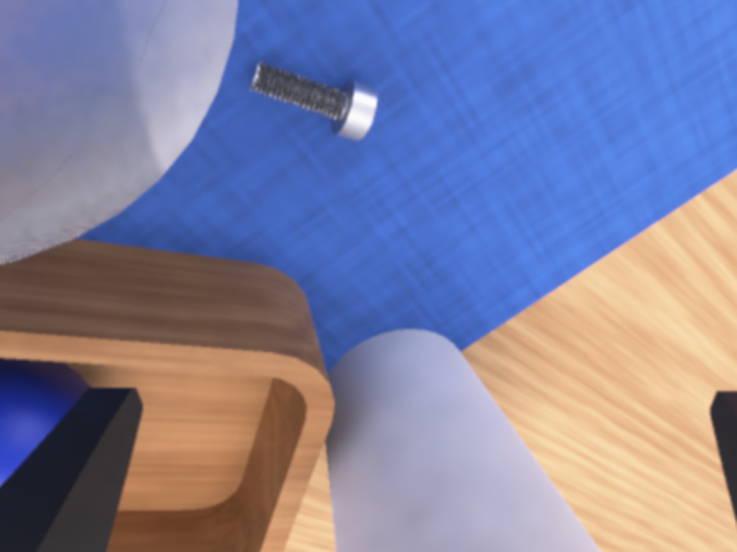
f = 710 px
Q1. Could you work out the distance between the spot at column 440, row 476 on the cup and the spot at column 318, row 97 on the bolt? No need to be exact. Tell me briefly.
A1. ~11 centimetres

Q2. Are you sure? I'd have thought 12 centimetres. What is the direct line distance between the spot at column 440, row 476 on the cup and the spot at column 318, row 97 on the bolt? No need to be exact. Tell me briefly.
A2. They're about 11 centimetres apart.

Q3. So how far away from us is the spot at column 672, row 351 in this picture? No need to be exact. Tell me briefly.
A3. The spot at column 672, row 351 sits about 29 centimetres away.

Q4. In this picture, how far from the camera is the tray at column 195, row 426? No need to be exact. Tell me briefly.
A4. That's 25 centimetres.

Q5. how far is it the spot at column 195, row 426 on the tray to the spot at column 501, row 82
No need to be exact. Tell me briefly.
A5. That's roughly 15 centimetres.

